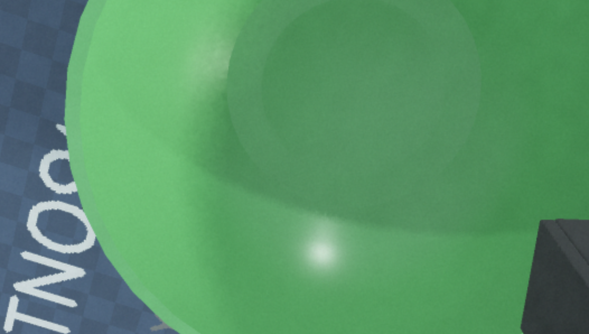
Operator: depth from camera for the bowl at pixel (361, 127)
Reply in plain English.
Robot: Its depth is about 18.9 cm.
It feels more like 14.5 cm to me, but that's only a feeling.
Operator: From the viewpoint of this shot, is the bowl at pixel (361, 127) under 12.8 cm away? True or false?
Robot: false
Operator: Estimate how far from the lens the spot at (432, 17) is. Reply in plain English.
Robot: I'd say 17.8 cm.
